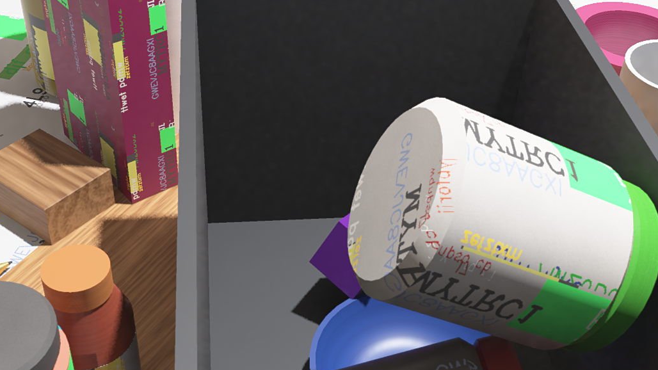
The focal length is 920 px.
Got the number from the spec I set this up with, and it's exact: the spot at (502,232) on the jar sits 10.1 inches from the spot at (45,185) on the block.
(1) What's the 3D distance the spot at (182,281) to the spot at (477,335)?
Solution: 7 inches
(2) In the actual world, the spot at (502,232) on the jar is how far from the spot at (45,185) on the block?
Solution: 10.1 inches
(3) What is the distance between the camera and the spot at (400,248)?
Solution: 10.2 inches
